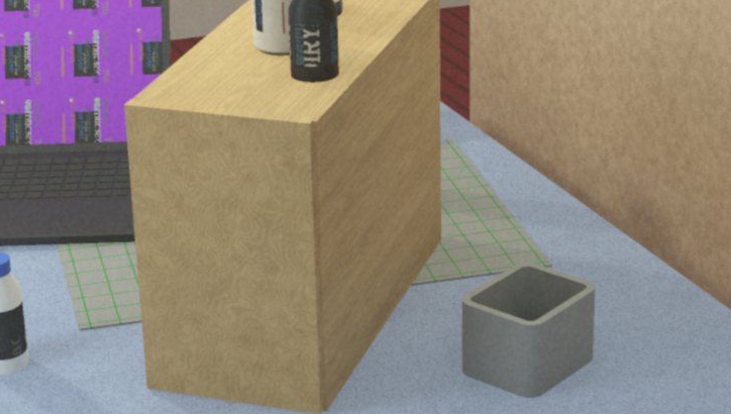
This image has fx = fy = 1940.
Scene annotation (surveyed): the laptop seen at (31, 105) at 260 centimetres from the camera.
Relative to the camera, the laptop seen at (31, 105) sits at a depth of 260 centimetres.
